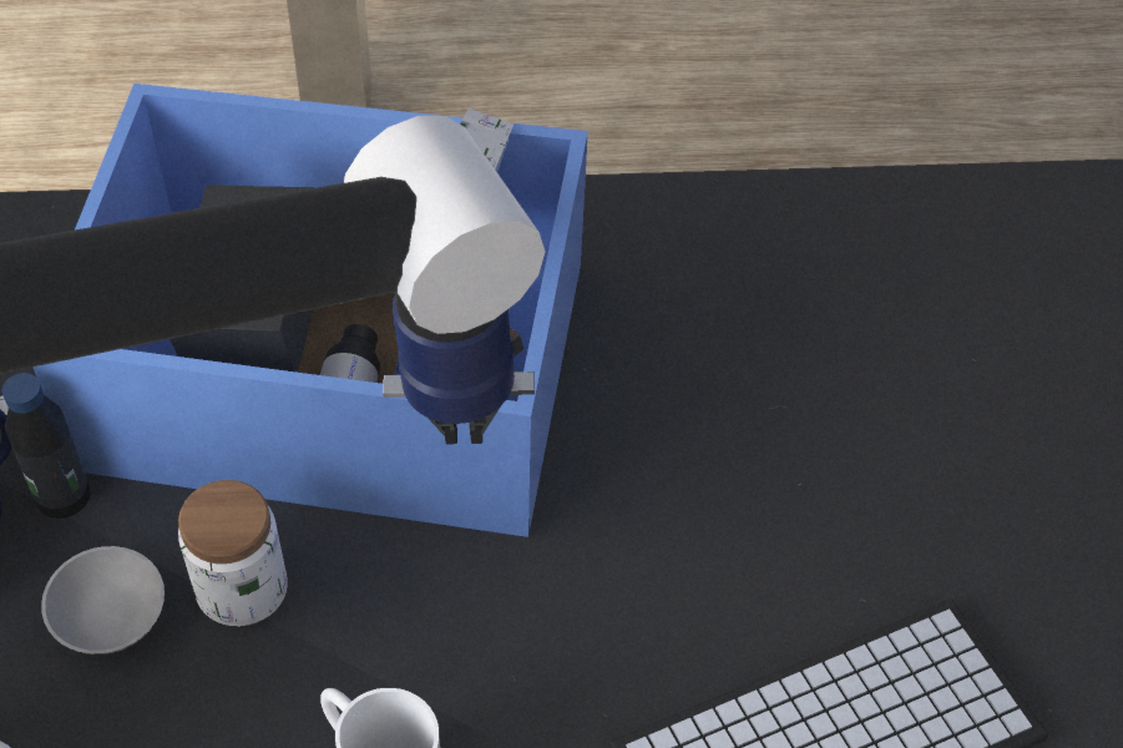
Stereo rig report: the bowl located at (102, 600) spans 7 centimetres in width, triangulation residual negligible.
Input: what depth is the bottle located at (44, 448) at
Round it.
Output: ~99 centimetres
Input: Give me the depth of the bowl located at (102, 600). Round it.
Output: ~102 centimetres
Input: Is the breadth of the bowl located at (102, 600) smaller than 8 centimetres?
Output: Yes
